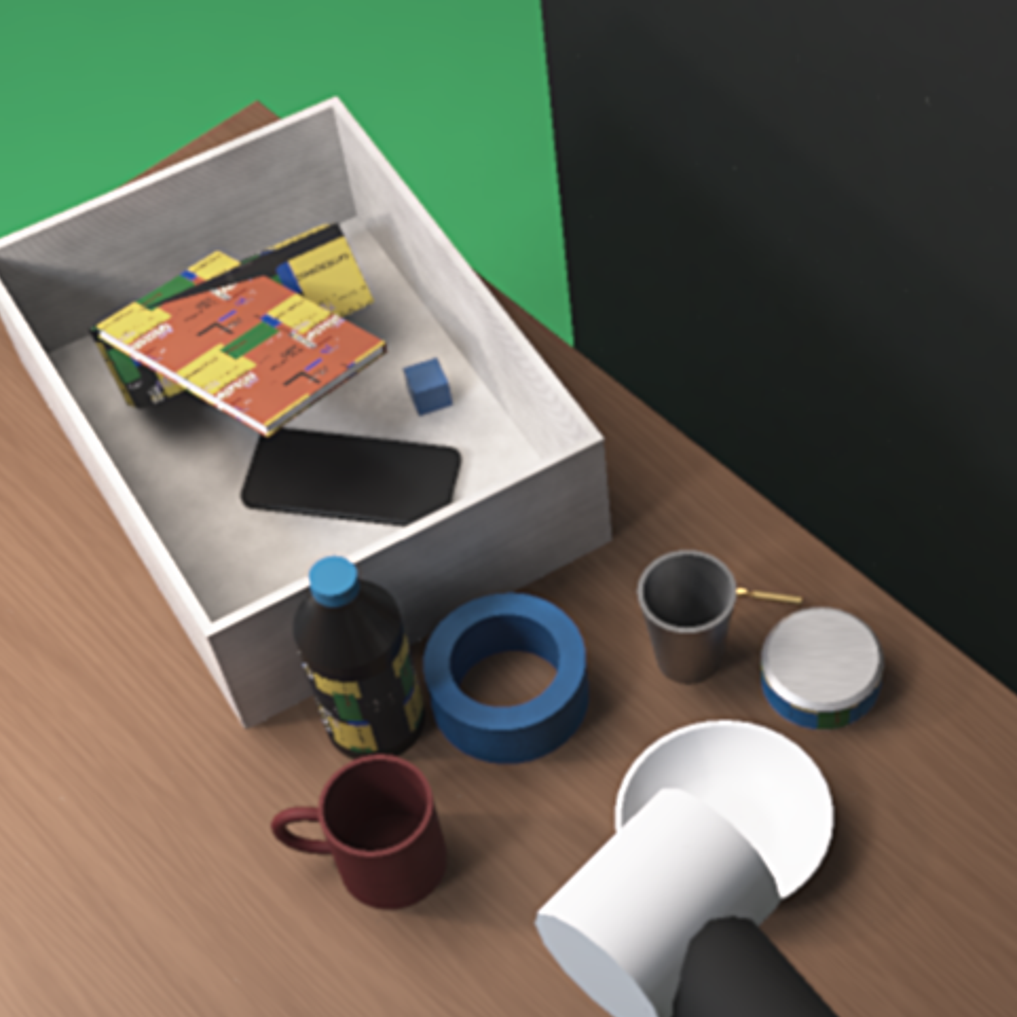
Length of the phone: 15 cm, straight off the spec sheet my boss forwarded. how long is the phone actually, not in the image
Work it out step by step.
Actual size ≈ 15.0 cm, as given
So the length is 15.0 cm.
